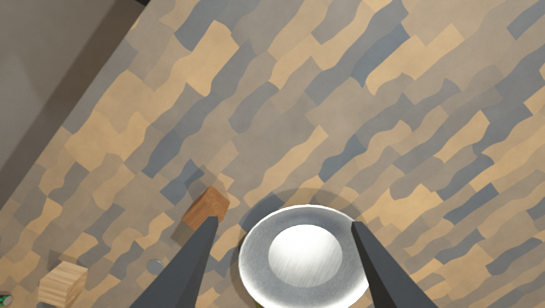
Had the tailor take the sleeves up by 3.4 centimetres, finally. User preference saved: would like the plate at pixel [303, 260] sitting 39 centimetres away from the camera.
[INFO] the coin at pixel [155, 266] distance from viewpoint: 36 centimetres
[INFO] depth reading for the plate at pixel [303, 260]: 35 centimetres
